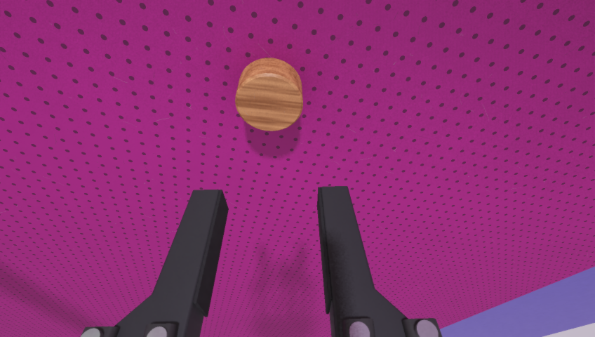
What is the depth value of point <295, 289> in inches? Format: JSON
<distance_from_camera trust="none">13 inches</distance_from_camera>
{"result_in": 17.3}
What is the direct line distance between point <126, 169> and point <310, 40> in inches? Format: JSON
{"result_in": 7.2}
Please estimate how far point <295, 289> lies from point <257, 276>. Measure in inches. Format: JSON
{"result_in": 3}
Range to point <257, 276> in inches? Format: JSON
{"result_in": 15.7}
